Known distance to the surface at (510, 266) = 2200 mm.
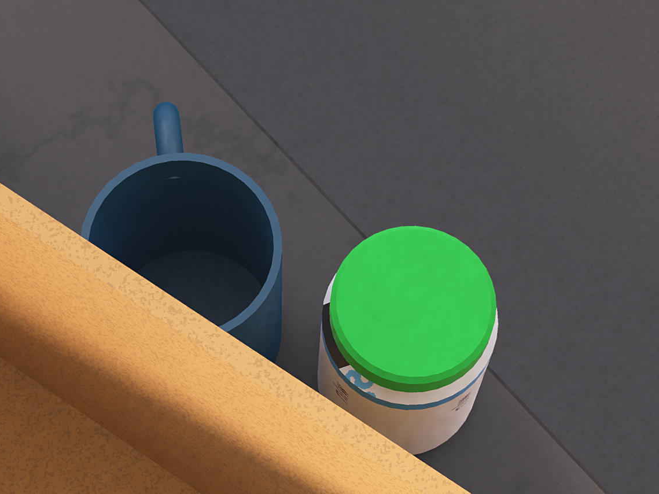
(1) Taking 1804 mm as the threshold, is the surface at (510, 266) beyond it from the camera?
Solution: Yep.
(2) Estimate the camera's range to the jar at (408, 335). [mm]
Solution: 873
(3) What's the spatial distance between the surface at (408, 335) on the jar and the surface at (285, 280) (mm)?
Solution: 164
